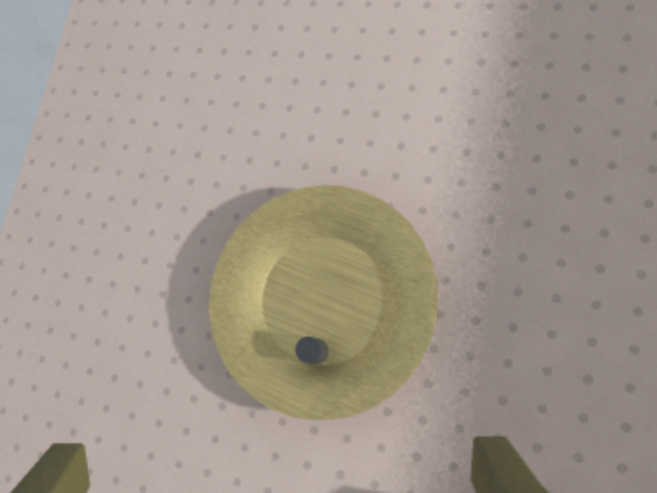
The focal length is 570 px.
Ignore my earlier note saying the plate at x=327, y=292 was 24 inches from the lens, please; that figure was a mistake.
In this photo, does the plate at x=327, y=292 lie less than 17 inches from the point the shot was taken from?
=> Yes
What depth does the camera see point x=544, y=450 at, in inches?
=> Approximately 13 inches
